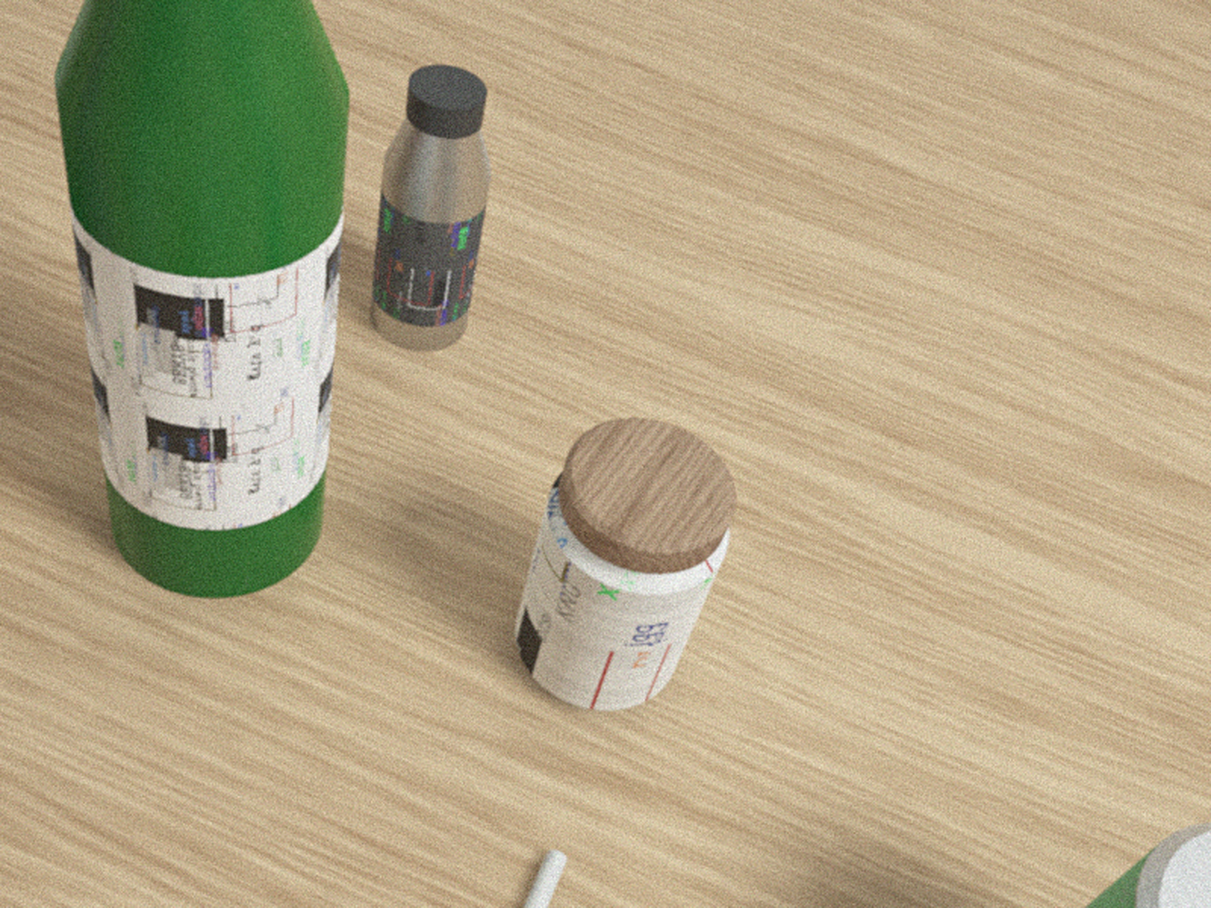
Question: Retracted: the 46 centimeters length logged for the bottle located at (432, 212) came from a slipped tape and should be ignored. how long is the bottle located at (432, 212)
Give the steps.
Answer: Distance from the camera: about 52.6 cm
Edge pixels: (419, 350), (447, 65)
Span in the image = sqrt((447 - 419)^2 + (350 - 65)^2) = 286 px
Focal length: about 1290 px
Actual span = distance from the camera * span in the image / focal length = 52.6 * 286 / 1290 = 11.7 cm
